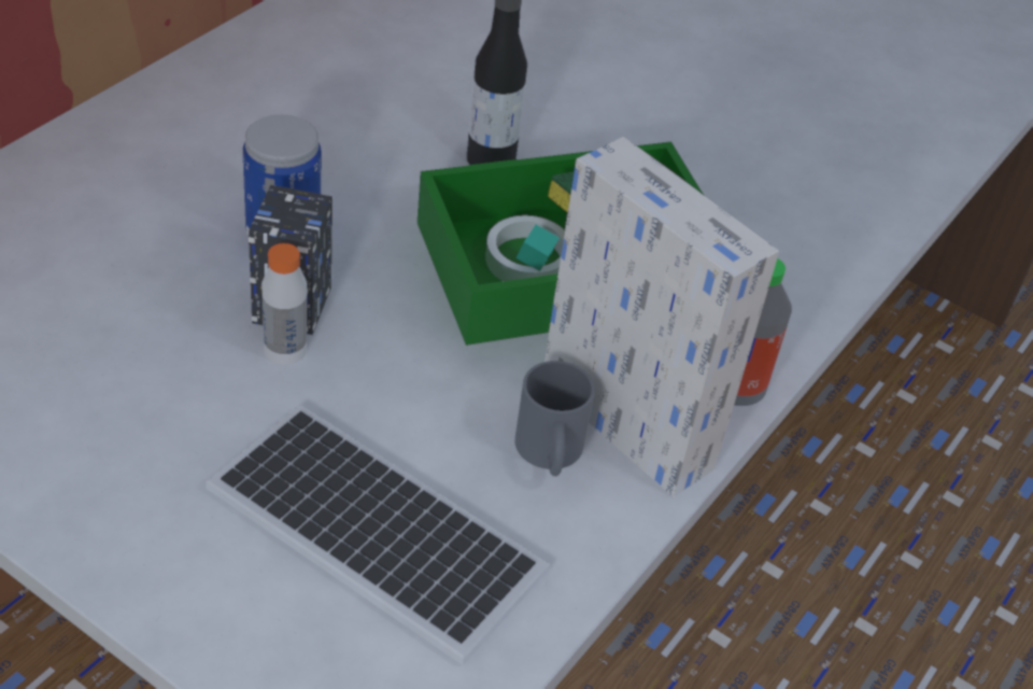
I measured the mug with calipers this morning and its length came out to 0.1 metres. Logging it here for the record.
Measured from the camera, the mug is 1.4 metres away.
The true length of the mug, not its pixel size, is 0.1 metres.
